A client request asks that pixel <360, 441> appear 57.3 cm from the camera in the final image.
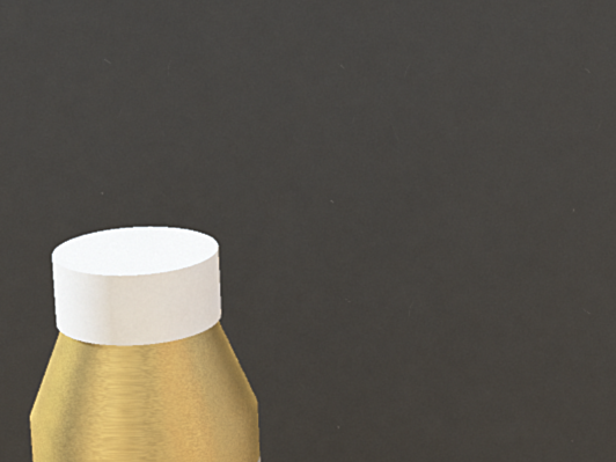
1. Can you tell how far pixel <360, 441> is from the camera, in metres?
0.452 meters.
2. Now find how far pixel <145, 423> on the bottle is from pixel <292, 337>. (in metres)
0.112 meters.
